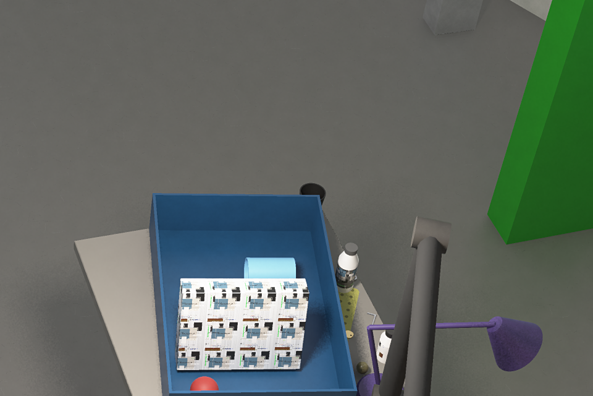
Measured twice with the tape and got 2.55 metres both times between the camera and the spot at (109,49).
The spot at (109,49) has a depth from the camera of 2.55 metres.
